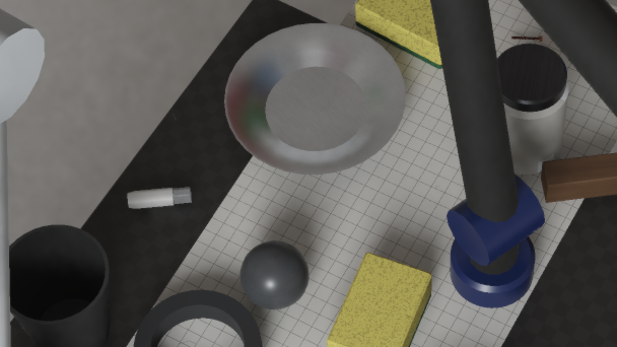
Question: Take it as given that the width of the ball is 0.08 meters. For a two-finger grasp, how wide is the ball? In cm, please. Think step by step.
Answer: Physical size ~ 8.0 cm (given)
So the width is 8.0 cm.
